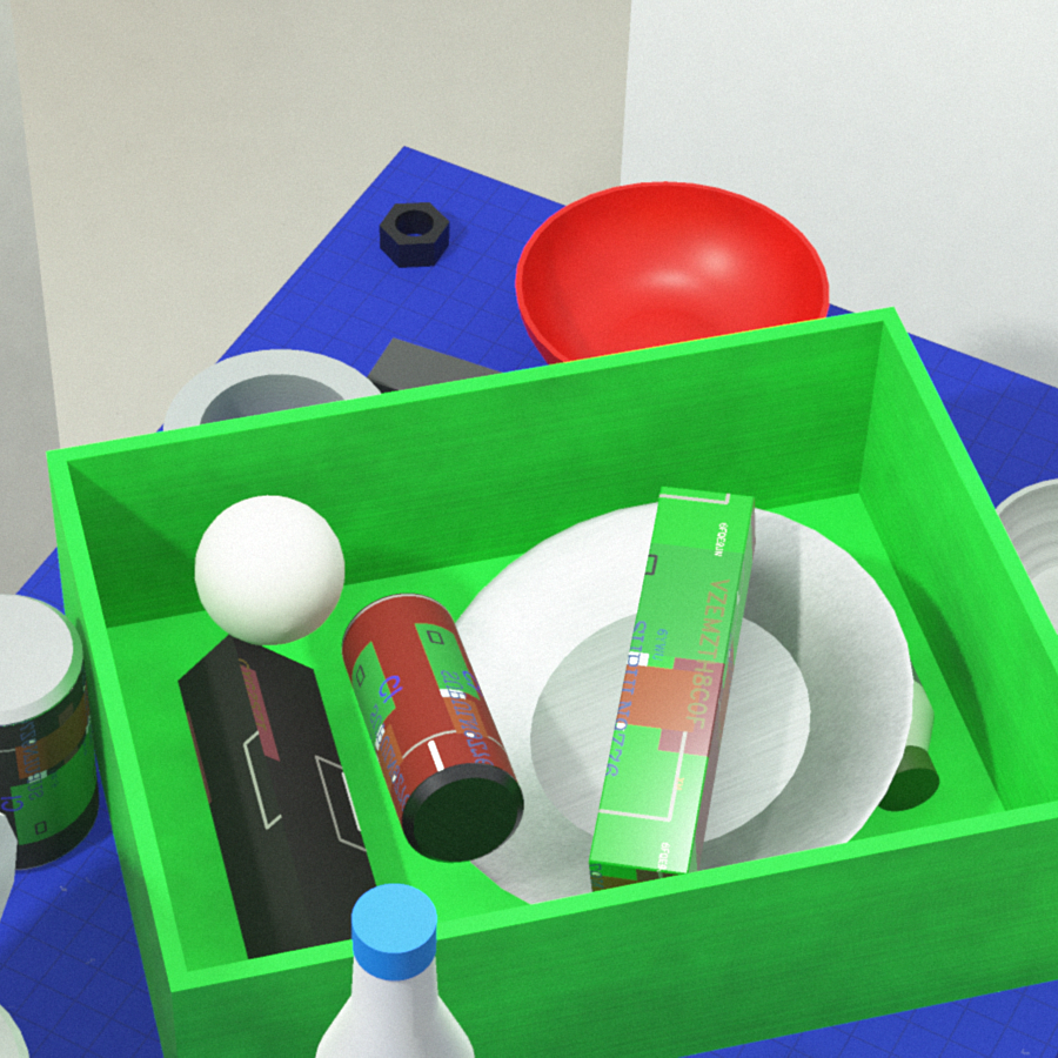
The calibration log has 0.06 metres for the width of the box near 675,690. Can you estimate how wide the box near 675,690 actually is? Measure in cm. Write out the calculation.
Physical size = 6.0 cm, as given
So the width is 6.0 cm.
